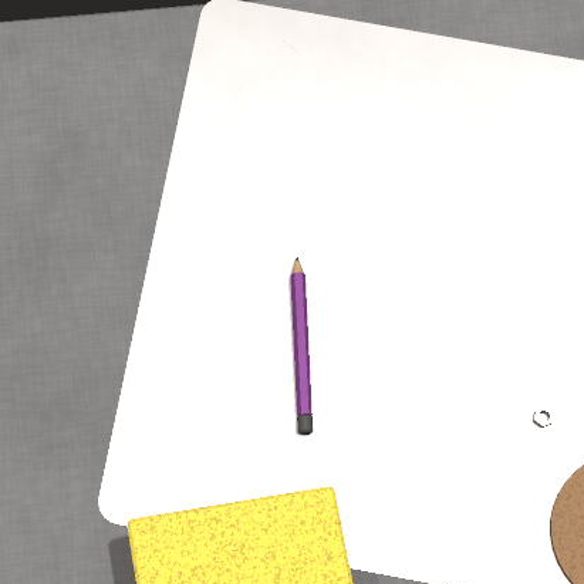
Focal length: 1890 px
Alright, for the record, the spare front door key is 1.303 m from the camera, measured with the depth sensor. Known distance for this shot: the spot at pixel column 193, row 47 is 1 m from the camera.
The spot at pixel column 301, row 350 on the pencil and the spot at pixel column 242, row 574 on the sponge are 0.125 m apart.
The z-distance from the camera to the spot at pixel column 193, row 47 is 1 m.
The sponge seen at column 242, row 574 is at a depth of 0.874 m.
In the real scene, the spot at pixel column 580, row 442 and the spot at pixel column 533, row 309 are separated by 0.072 m, point to point.
